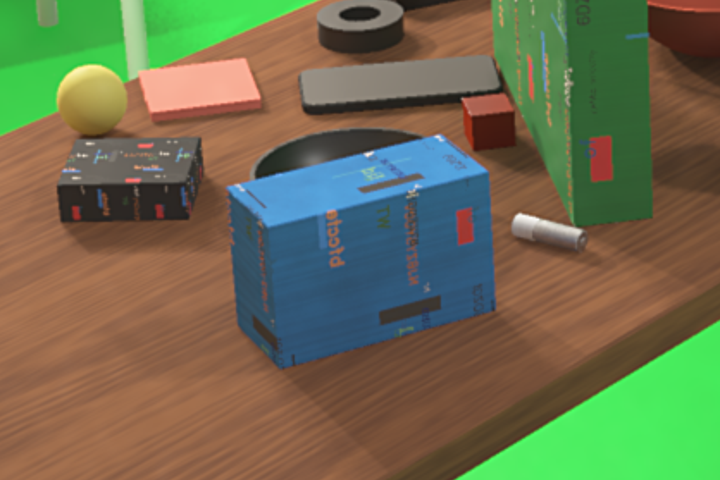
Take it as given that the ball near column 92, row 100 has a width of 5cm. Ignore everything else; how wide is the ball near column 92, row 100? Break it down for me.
True span: about 5.0 cm (as stated)
No estimate is needed, so the answer is 5.0 cm.
